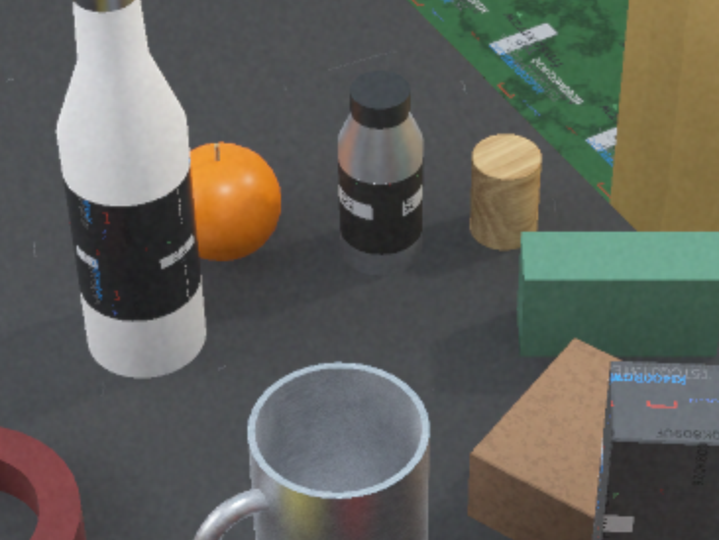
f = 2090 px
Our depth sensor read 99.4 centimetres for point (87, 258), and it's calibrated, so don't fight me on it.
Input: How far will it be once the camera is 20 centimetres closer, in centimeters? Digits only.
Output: 79.4
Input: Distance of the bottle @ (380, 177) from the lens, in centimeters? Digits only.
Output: 104.4
